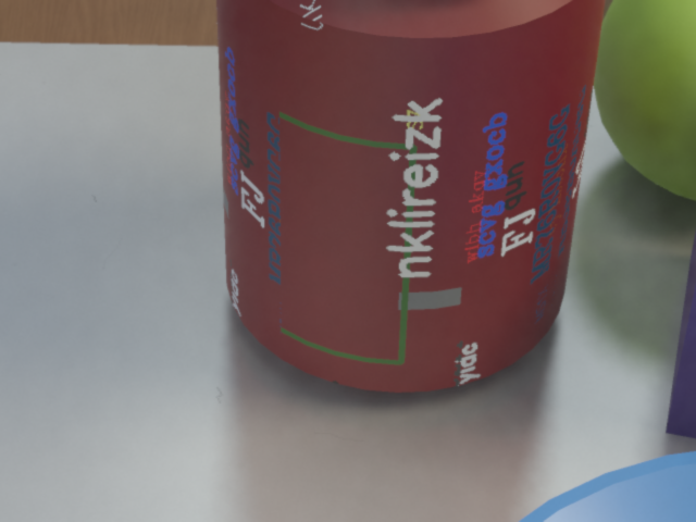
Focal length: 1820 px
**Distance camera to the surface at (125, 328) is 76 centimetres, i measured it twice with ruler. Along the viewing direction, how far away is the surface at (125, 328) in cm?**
76 centimeters.

